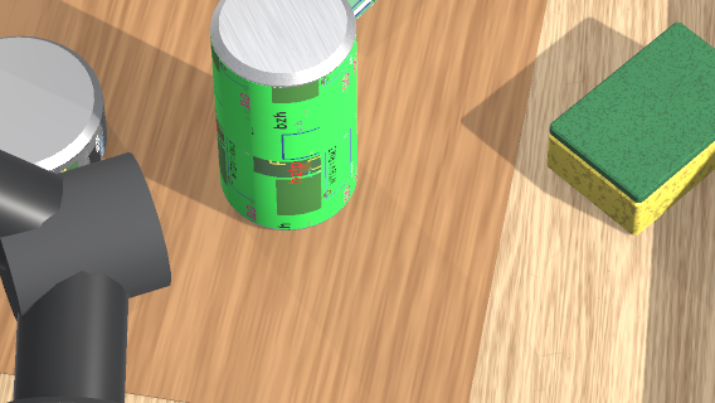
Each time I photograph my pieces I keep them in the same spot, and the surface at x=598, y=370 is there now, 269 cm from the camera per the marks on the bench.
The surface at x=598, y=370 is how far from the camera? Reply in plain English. The surface at x=598, y=370 sits 269 cm from the camera.
